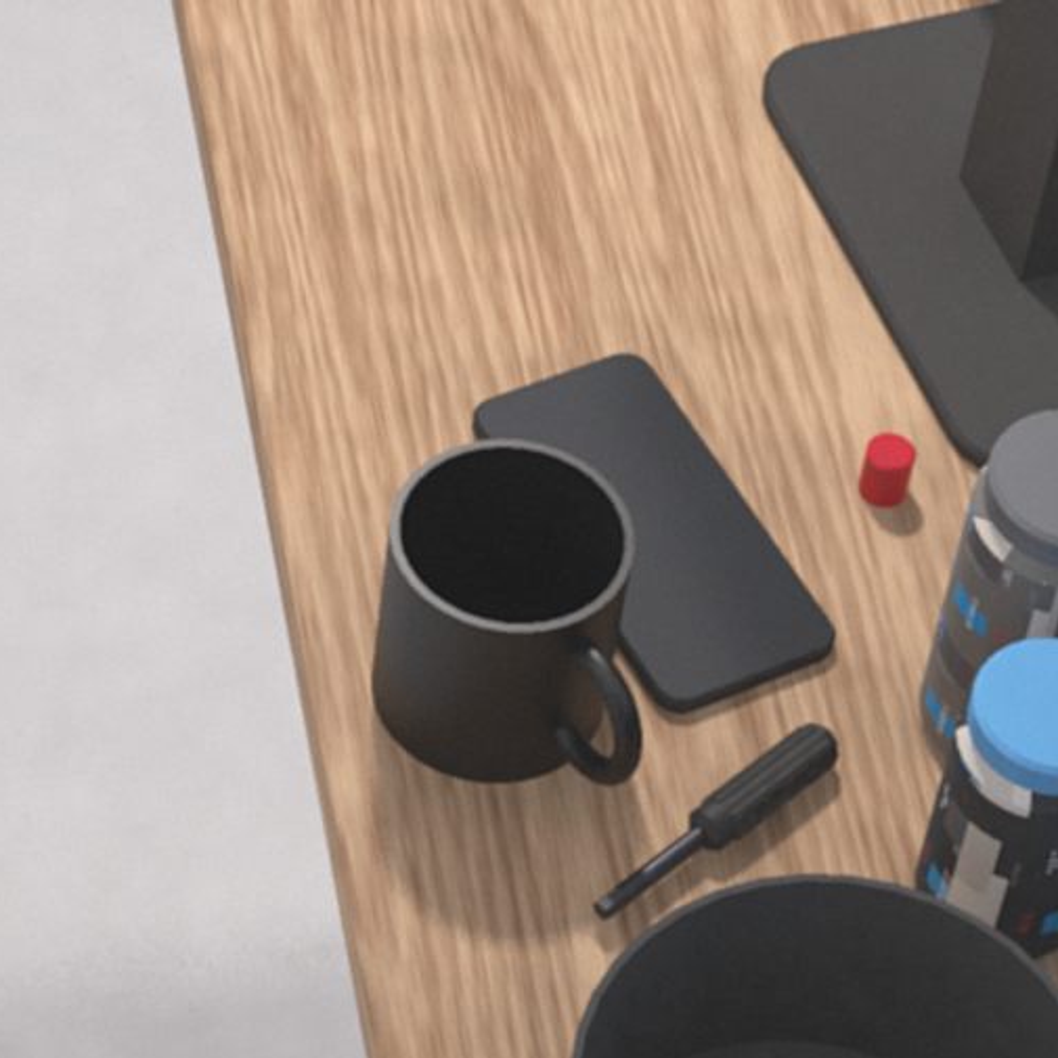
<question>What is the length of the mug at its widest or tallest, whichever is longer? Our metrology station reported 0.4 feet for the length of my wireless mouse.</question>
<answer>0.4 feet</answer>
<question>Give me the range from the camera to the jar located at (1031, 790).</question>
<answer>5.4 feet</answer>
